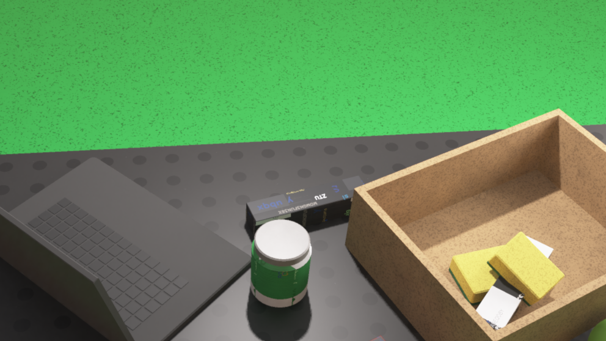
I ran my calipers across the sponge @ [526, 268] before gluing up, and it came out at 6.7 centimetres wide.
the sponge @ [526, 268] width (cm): 6.7
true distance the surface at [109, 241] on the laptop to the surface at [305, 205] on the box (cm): 23.3
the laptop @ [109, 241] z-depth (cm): 89.1
